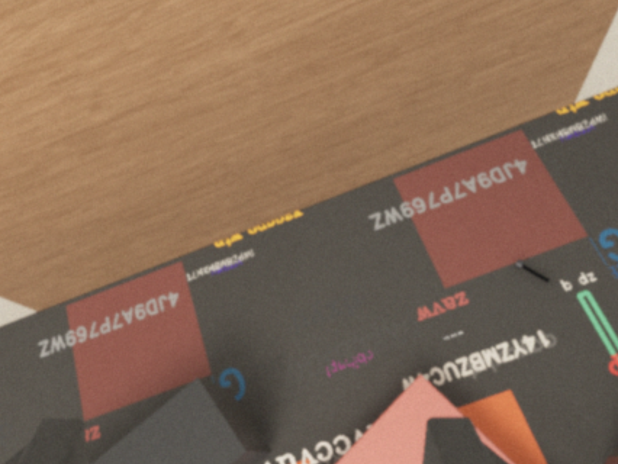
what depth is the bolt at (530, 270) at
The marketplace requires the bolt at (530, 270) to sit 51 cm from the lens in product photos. It's roughly 40.9 cm from the lens.
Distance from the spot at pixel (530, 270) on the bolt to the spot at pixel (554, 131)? It's about 11.1 cm.
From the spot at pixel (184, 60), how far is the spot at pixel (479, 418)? Approximately 46.6 cm.
